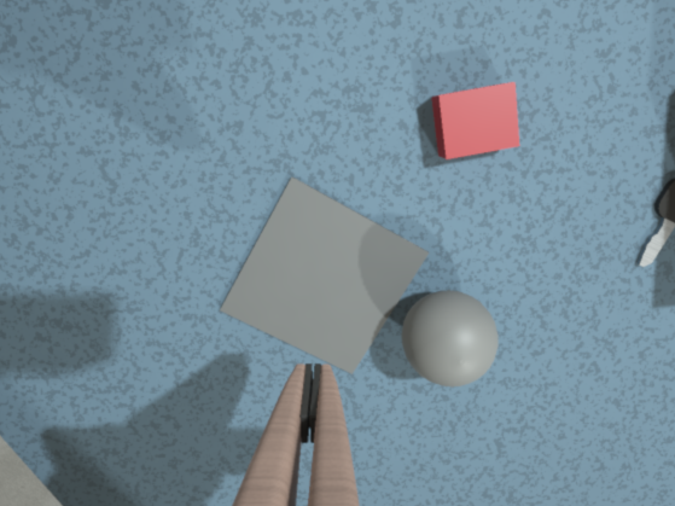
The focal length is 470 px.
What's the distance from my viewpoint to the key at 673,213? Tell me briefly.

The distance from the camera to the key at 673,213 is 7.9 inches.

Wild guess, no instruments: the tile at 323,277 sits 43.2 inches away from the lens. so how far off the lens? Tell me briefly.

The range from the camera to the tile at 323,277 is 8.2 inches.

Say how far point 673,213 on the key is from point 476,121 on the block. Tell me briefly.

Straight-line distance, point 673,213 on the key to point 476,121 on the block: 4.1 inches.

